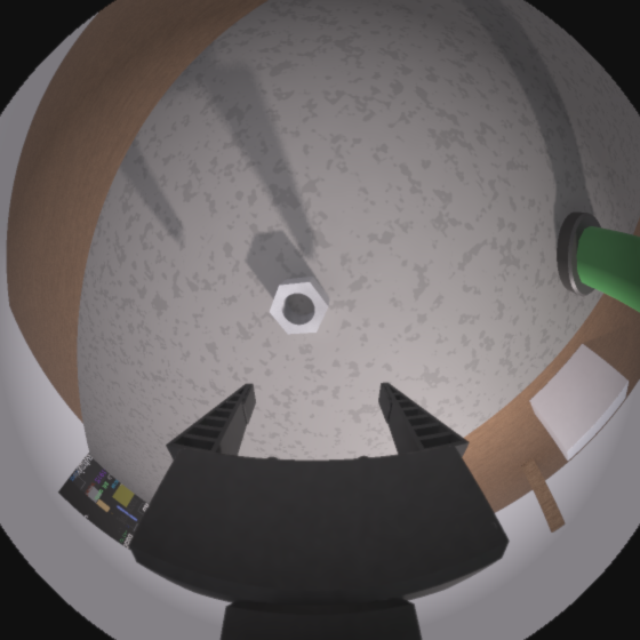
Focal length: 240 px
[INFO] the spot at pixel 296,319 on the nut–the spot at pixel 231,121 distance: 18 cm
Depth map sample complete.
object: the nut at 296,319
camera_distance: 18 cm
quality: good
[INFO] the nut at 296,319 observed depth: 18 cm
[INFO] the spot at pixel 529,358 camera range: 18 cm
